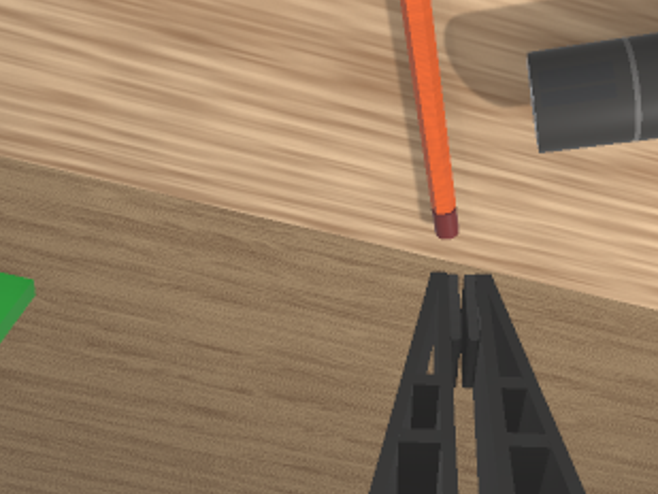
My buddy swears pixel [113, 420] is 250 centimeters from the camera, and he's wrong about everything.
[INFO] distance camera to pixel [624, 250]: 25.3 centimeters.
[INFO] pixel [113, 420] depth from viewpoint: 218.7 centimeters.
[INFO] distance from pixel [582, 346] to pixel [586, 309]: 13.4 centimeters.
